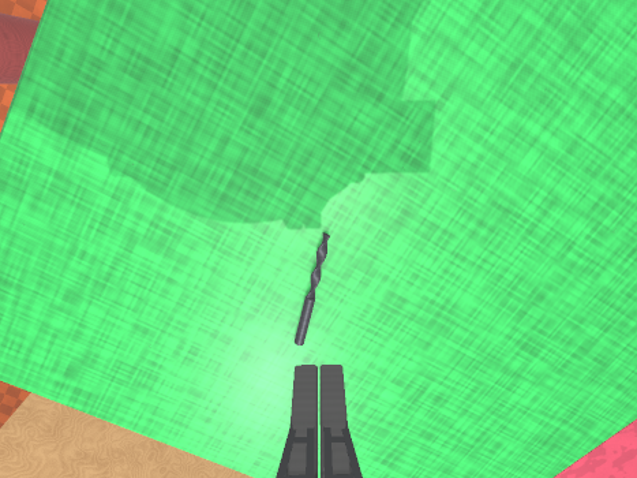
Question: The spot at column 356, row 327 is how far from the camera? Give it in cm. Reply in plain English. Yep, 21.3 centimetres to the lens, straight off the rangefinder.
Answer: The stated value is 21.3 centimetres.

